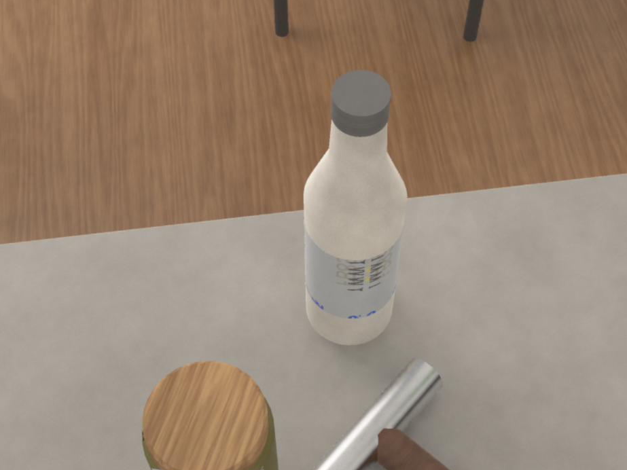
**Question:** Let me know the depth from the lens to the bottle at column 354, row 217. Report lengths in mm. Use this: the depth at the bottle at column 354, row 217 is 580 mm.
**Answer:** 580 mm

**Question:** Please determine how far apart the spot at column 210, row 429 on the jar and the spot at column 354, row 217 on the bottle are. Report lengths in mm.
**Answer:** 145 mm

